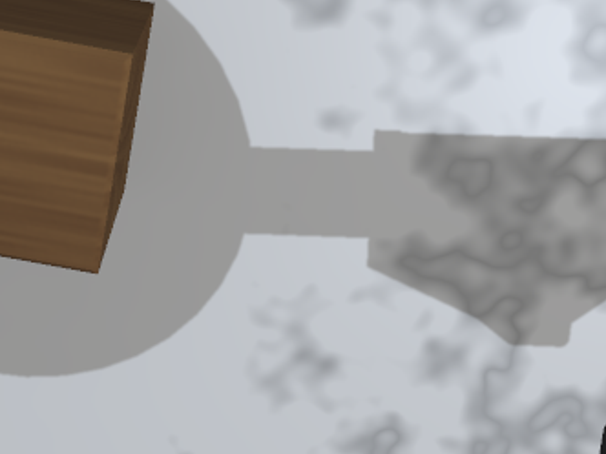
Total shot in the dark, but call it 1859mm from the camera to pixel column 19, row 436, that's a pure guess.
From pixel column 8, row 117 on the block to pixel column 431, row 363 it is 78mm.
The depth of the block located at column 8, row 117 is 115mm.
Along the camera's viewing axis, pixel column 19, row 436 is 167mm out.
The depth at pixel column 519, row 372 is 164mm.
